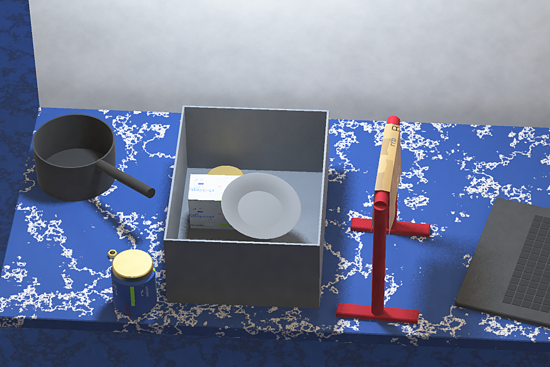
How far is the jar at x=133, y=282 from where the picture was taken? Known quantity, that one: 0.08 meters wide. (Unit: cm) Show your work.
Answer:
Physical size ≈ 8.0 cm, as given
Edges: (111, 284), (155, 280)
Apparent size = √((155 - 111)² + (284 - 280)²) = 44 px
Focal length ≈ 2310 px
Depth = focal length × physical size / apparent size = 2310 × 8.0 / 44 = 420.0 cm
